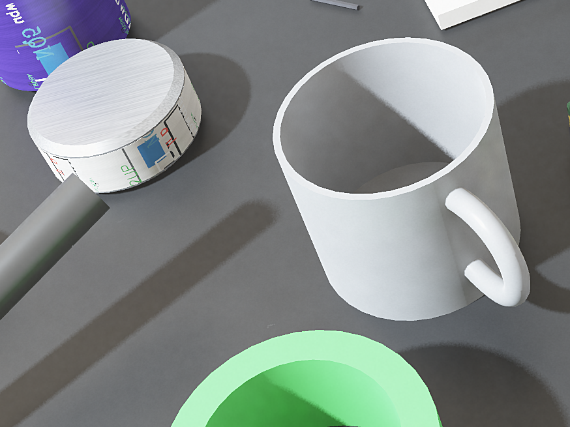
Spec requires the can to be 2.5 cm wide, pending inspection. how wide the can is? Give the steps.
Depth: about 57.9 cm
Edge pixels: (40, 151), (189, 80)
Size in pixels = sqrt((189 - 40)^2 + (151 - 80)^2) = 165 px
Focal length: about 1160 px
True size = depth * size in pixels / focal length = 57.9 * 165 / 1160 = 8.2 cm
